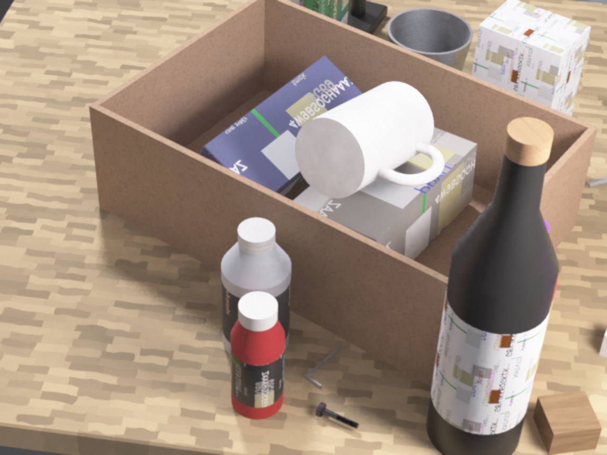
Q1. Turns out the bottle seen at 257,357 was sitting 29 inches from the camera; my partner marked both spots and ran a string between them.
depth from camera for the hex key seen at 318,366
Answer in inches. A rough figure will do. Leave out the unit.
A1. 32

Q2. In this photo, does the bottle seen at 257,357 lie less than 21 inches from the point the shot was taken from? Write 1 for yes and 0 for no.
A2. 0

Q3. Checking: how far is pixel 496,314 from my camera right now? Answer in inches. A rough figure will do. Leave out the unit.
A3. 26

